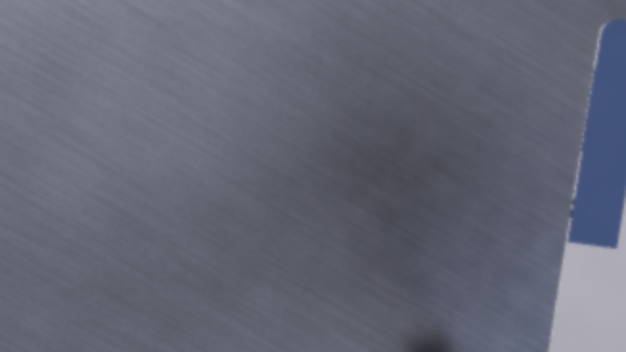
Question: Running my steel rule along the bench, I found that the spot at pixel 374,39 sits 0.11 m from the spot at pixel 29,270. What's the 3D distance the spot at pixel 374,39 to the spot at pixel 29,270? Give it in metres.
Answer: 0.11 m

